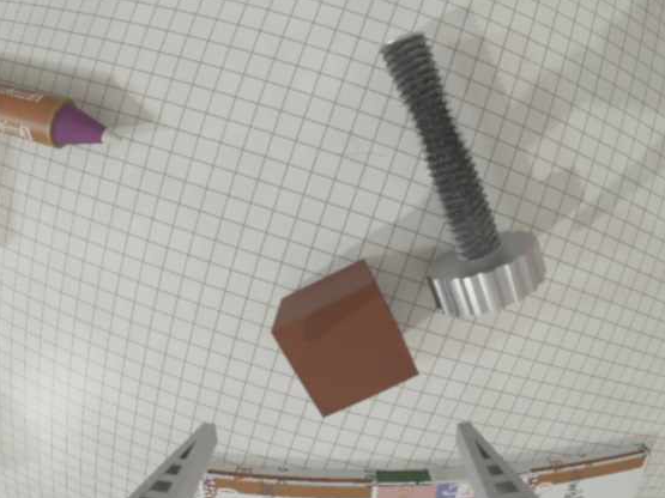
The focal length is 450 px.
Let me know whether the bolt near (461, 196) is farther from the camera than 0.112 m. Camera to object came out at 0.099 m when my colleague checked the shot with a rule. no
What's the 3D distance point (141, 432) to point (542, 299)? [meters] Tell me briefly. I get 0.136 m.
